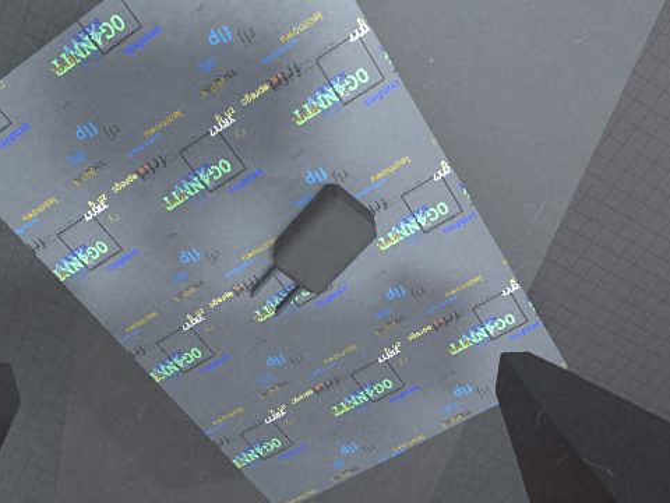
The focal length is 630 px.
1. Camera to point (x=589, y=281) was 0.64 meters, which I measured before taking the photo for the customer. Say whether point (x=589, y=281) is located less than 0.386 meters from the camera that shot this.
No.
